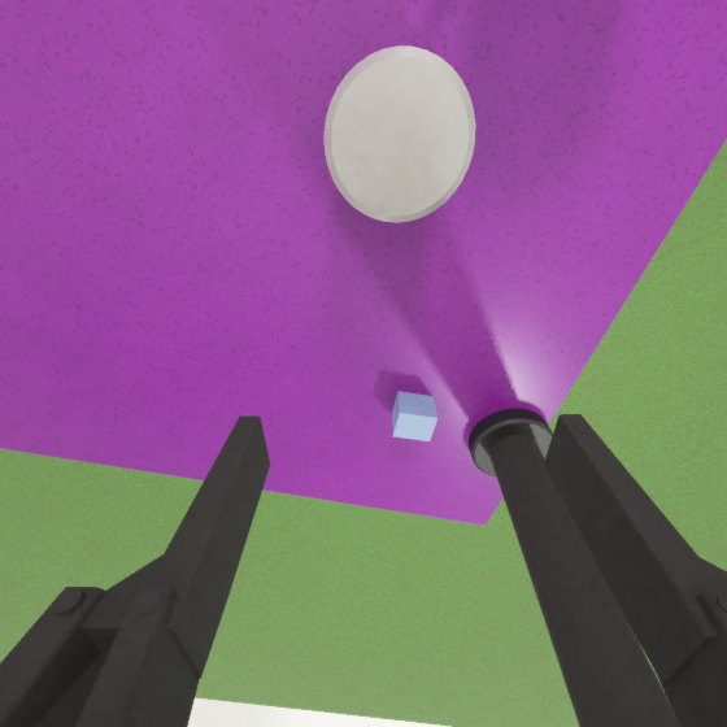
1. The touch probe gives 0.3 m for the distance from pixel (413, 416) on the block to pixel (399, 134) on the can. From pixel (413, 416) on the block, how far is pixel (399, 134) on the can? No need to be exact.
0.3 m
